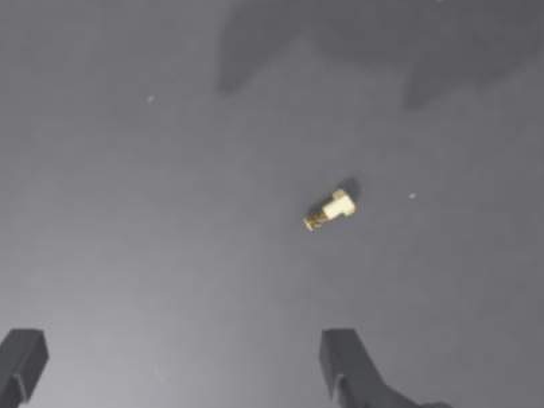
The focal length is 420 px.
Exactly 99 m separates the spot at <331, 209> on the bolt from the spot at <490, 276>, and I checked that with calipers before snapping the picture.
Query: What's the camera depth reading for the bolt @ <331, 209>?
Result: 239 millimeters
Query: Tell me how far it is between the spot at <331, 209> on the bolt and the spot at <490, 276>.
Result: Roughly 99 millimeters. The 99 m figure must have the wrong number or unit.
